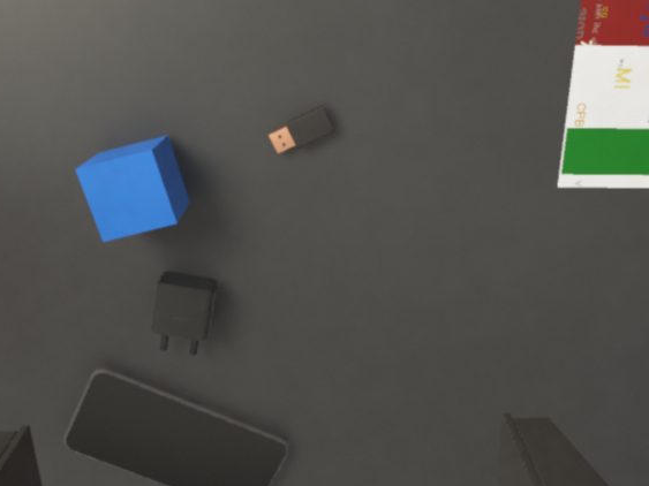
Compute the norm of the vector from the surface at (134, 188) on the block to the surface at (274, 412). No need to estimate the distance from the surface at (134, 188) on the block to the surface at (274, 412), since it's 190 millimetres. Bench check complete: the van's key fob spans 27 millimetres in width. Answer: 190 millimetres
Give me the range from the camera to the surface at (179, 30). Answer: About 381 millimetres
